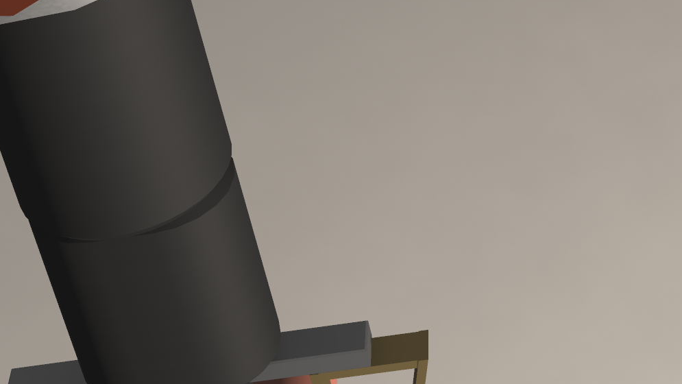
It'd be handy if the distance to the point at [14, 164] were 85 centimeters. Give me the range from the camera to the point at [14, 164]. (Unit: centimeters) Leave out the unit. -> 52.5
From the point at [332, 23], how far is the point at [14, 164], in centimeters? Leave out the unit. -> 69.3
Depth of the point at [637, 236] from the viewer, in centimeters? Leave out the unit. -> 114.2
